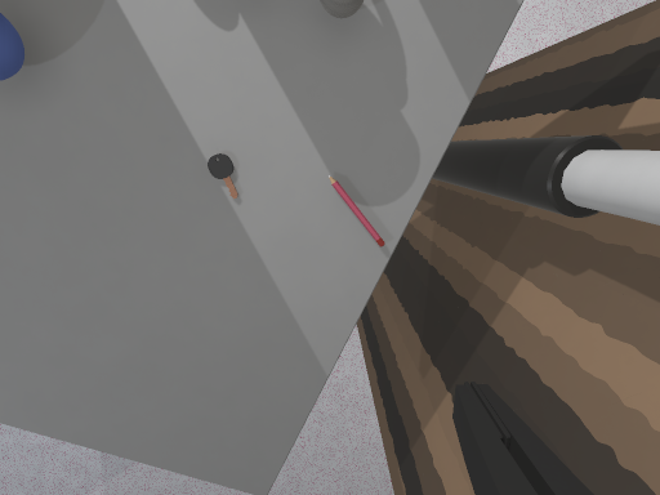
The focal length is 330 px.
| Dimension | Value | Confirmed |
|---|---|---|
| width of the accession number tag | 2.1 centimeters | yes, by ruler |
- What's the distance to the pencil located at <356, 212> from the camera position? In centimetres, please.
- The camera sees the pencil located at <356, 212> at a depth of 38 centimeters.
